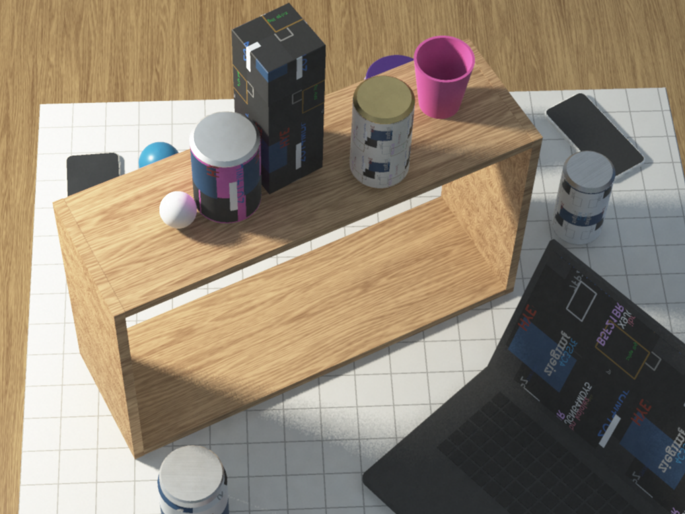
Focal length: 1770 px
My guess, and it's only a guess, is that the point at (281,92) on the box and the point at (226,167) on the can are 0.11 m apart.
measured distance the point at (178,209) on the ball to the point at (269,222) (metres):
0.1
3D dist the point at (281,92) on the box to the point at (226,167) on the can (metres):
0.1
